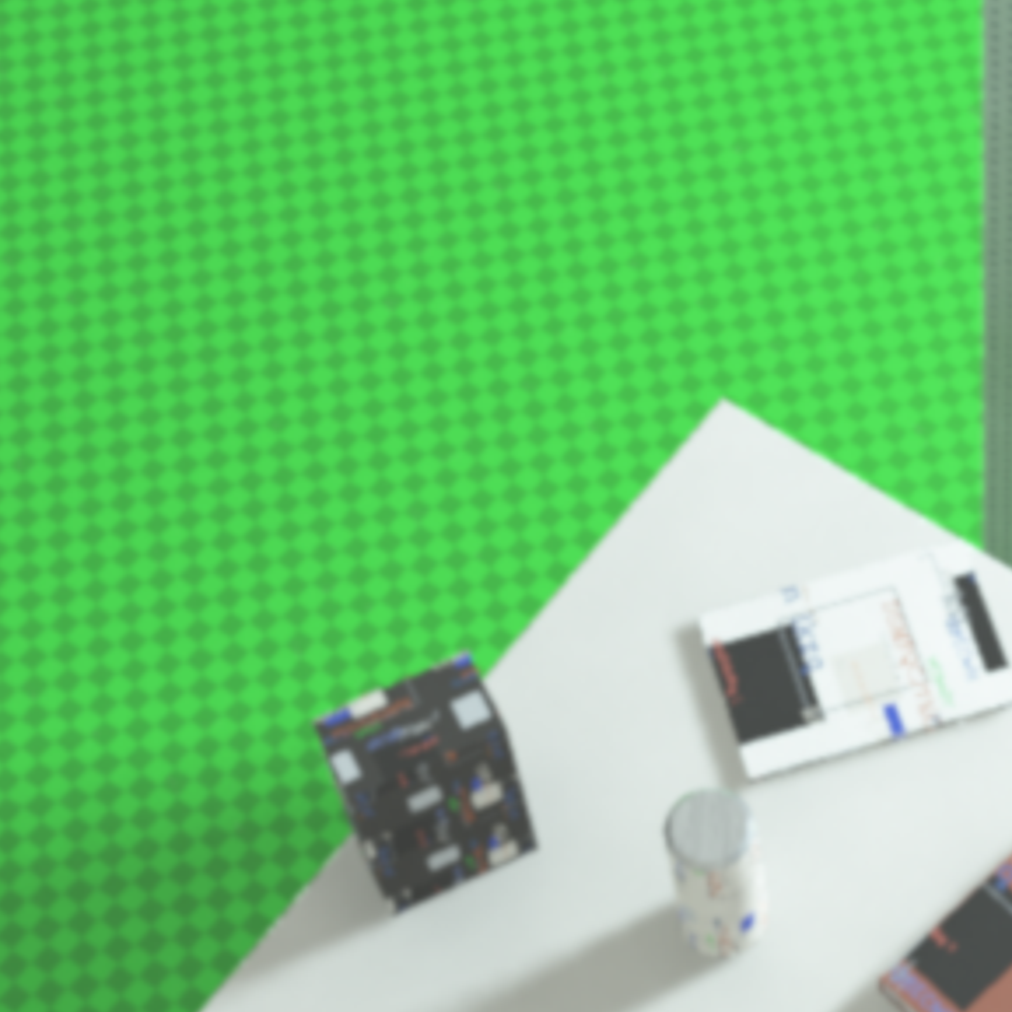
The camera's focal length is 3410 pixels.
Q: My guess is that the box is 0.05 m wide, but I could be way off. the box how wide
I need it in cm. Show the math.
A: Distance ≈ 198.0 cm
Edge pixels: (350, 819), (510, 747)
Apparent span = sqrt((510 - 350)^2 + (819 - 747)^2) = 175 px
True span = distance * apparent span / focal length = 198.0 * 175 / 3410 = 10.2 cm
